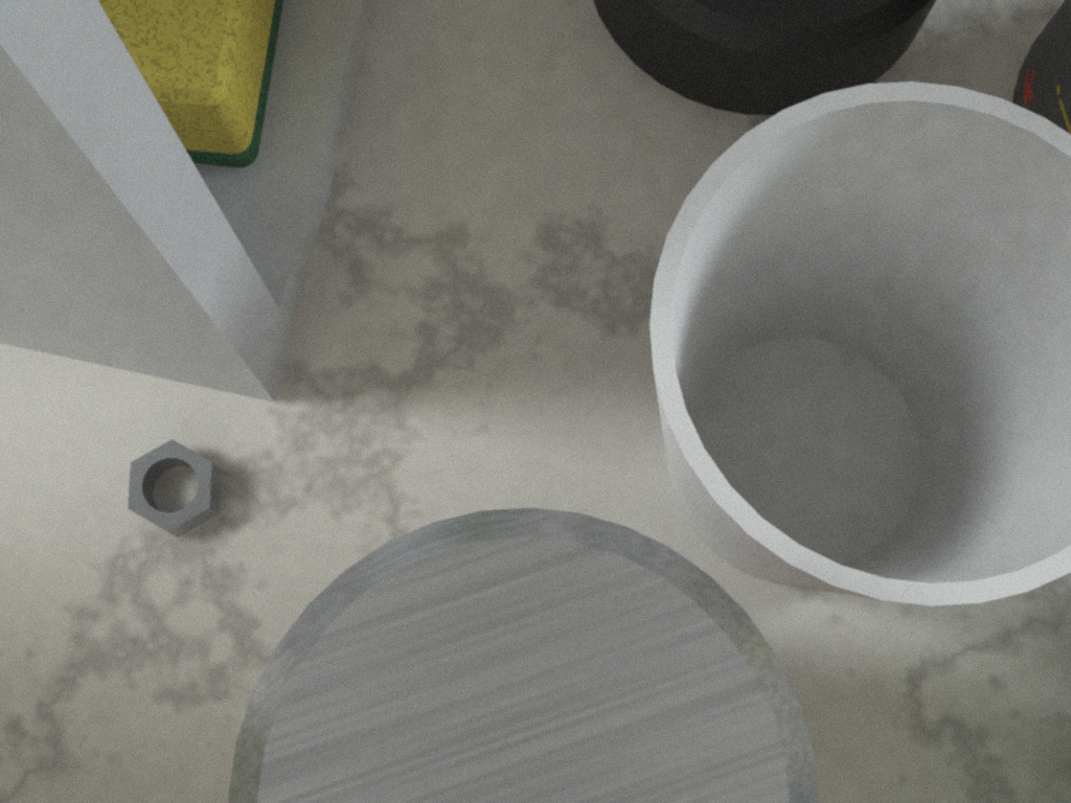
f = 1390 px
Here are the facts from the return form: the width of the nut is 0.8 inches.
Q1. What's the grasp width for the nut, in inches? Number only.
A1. 0.8

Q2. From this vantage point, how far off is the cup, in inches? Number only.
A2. 11.3

